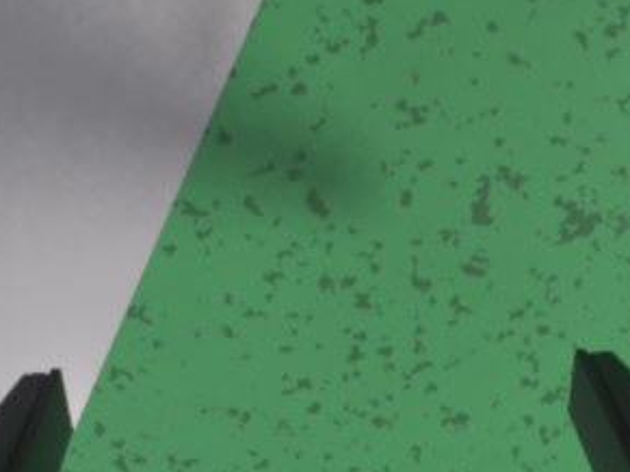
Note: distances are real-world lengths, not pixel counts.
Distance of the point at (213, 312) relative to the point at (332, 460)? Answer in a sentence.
My estimate is 1.4 inches.
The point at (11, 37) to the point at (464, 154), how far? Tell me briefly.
Around 2.5 inches.
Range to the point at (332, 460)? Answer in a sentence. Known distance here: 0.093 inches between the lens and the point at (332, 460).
That 0.093 inches doesn't fit this picture. I'd estimate 6 inches.
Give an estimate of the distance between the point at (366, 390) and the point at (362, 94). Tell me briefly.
Around 1.9 inches, point to point.
